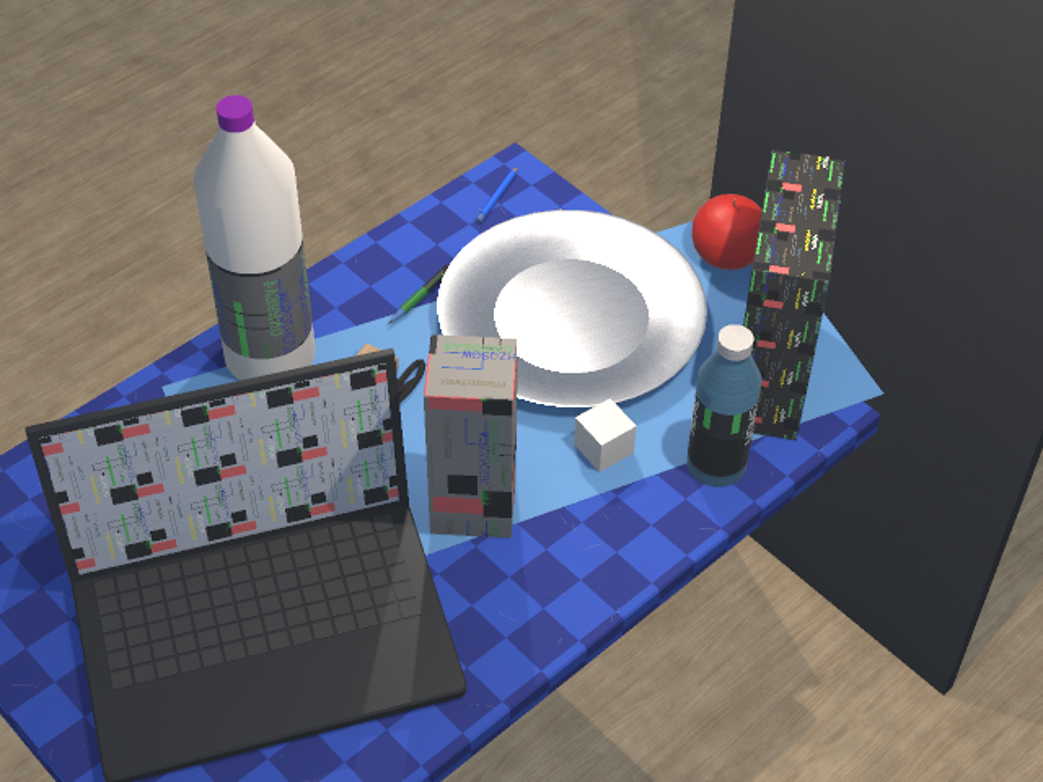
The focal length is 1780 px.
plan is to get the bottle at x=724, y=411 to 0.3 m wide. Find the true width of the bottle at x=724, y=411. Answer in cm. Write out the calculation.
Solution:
Depth: about 155.9 cm
Endpoints: (694, 401), (755, 410)
Apparent size = sqrt((755 - 694)^2 + (410 - 401)^2) = 62 px
Actual size = depth * apparent size / focal length = 155.9 * 62 / 1780 = 5.4 cm
